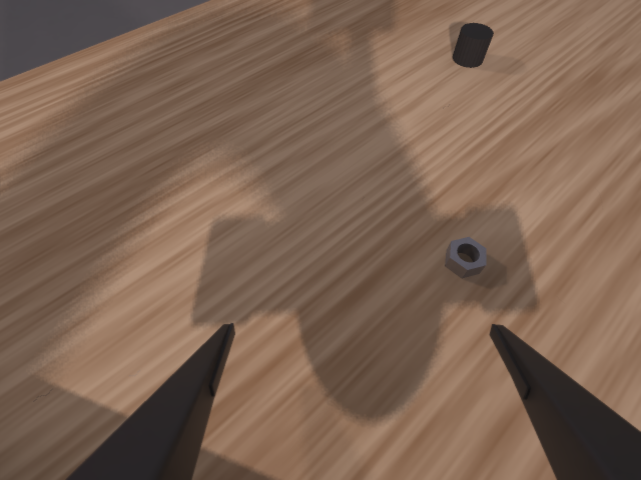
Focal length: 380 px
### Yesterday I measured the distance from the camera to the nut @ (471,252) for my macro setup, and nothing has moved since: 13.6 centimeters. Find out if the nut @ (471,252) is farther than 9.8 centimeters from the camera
yes

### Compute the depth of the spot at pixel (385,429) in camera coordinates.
10.7 centimeters

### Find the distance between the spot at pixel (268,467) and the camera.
10.1 centimeters

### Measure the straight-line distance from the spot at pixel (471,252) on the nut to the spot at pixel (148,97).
16.7 centimeters

